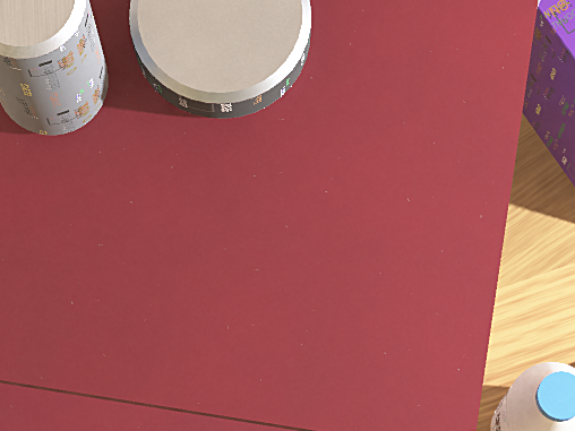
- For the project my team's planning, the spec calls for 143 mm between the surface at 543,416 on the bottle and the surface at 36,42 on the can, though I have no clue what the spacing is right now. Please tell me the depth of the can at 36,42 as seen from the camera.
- Depth: 954 mm.
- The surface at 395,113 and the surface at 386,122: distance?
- Somewhere around 6 mm.
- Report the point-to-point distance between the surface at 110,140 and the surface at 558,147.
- Approximately 578 mm.
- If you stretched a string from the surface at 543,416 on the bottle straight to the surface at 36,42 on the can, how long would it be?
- They're about 578 mm apart.
